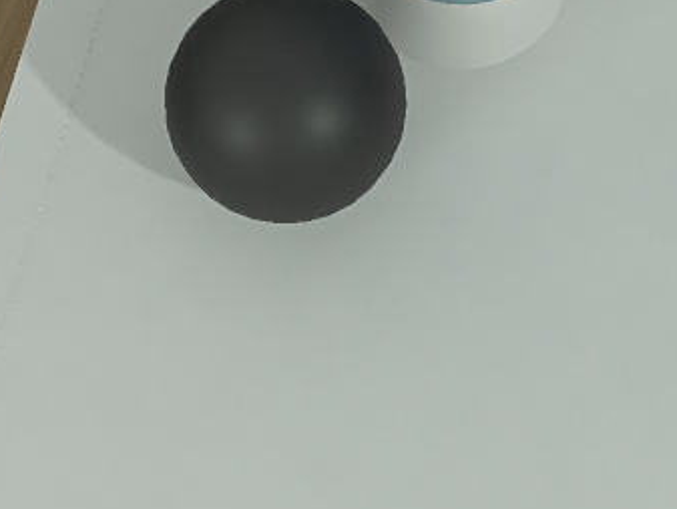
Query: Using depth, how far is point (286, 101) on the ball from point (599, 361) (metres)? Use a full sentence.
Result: The straight-line distance between point (286, 101) on the ball and point (599, 361) is 0.11 m.
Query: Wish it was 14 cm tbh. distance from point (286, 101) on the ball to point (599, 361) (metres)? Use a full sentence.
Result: Between point (286, 101) on the ball and point (599, 361), the distance is 0.11 m.
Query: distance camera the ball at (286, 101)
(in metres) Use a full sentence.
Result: The ball at (286, 101) is at a depth of 1.4 m.
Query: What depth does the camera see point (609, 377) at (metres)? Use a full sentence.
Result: Relative to the camera, point (609, 377) sits at a depth of 1.44 m.
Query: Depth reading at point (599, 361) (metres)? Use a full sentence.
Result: The camera sees point (599, 361) at a depth of 1.44 m.
